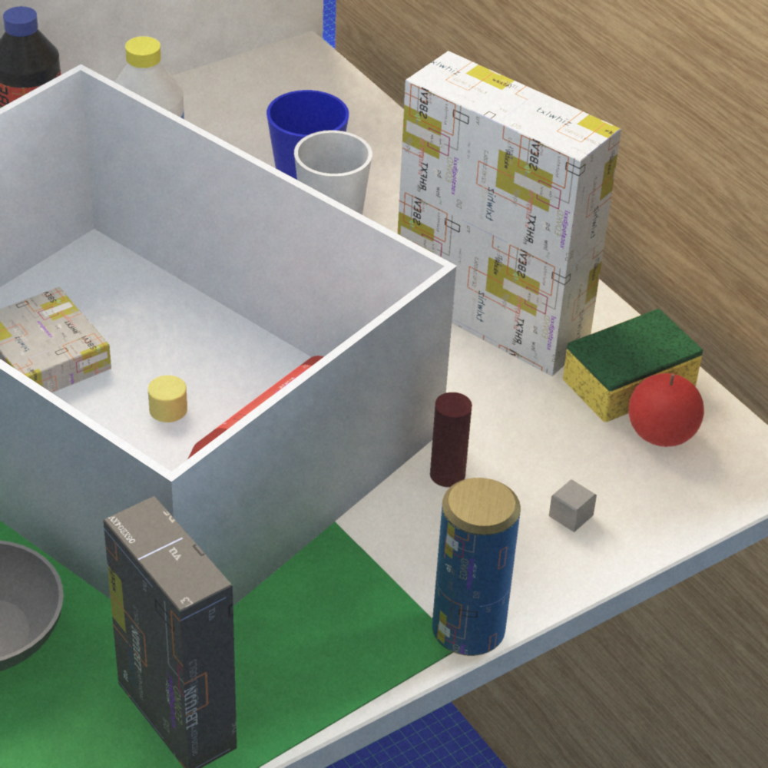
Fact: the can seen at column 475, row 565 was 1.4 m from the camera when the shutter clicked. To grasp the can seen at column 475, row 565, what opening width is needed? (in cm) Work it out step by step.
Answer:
Depth ≈ 140.0 cm, as given
Opposite edges: (437, 563), (512, 569)
Size in pixels = sqrt((512 - 437)^2 + (569 - 563)^2) = 75 px
Focal length ≈ 1860 px
True size = depth * size in pixels / focal length = 140.0 * 75 / 1860 = 5.6 cm
